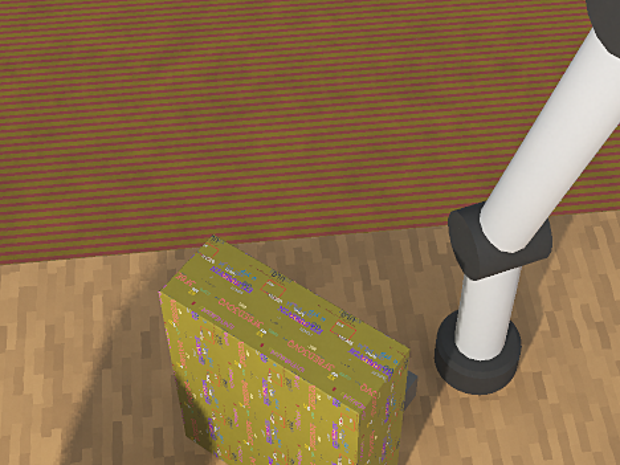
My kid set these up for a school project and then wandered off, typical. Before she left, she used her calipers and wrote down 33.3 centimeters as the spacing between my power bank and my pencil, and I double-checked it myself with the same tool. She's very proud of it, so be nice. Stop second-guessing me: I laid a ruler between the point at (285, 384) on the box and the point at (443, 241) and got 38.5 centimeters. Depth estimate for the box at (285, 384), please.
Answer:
The range from the camera to the box at (285, 384) is 88.3 centimeters.
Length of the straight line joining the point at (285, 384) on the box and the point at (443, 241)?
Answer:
The vector from the point at (285, 384) on the box to the point at (443, 241) has a length of 38.5 centimeters.
